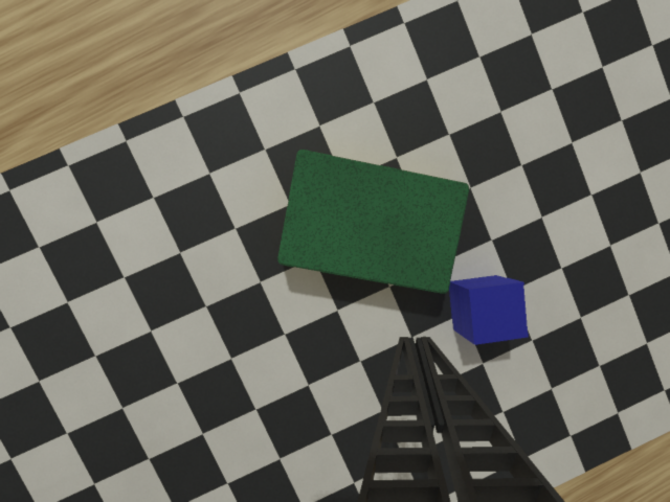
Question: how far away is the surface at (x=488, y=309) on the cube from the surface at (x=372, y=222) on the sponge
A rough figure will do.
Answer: 0.08 meters

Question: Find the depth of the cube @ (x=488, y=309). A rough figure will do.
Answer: 0.2 meters

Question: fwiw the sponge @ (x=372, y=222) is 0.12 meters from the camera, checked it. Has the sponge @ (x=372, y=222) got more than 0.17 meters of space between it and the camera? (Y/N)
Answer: N

